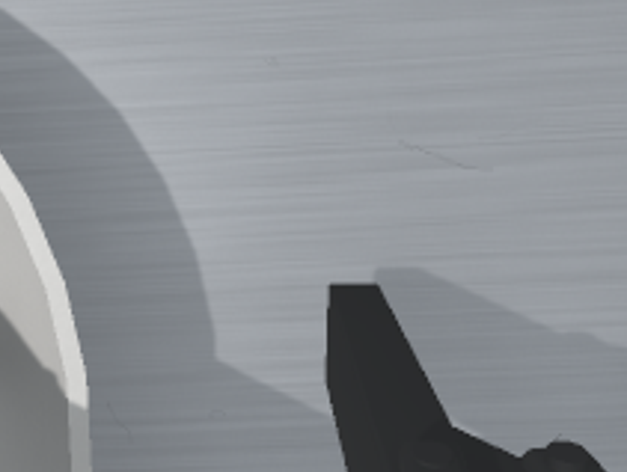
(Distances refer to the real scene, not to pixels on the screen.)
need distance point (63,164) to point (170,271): 28 mm
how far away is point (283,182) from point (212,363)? 36 mm
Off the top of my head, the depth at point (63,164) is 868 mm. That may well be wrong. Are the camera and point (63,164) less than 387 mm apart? Yes
